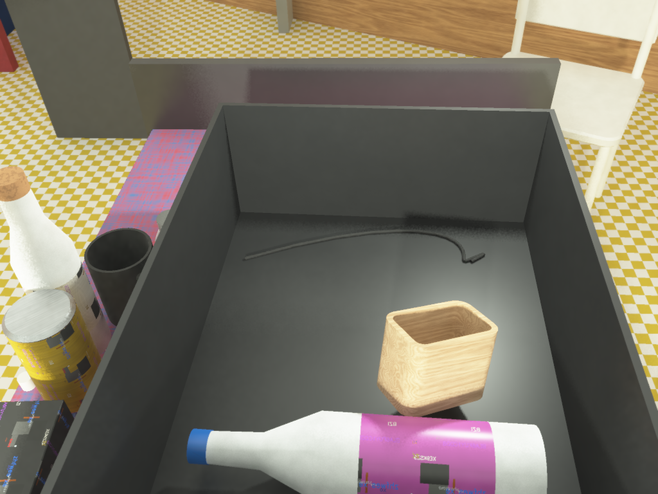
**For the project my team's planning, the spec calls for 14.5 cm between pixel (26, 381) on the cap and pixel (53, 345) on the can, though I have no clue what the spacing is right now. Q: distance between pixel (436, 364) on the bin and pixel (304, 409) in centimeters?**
That's roughly 15.9 cm.

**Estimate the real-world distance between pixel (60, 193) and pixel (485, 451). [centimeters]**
Close to 217.6 cm.

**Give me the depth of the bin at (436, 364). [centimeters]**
The depth is 53.2 cm.

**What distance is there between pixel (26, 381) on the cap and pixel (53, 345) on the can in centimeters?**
I get 11.7 cm.

